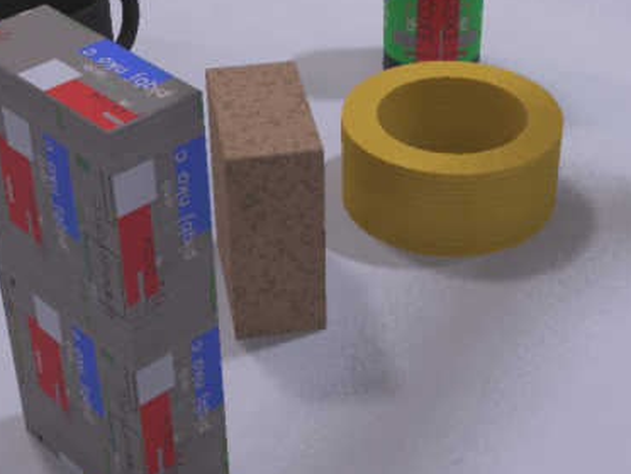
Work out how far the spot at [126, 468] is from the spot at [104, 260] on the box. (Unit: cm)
about 9.7 cm
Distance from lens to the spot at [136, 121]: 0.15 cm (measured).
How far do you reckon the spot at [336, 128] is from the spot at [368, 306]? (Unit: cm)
about 16 cm
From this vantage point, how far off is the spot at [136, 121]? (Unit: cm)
That 0.15 cm doesn't fit this picture. I'd estimate 42.3 cm.
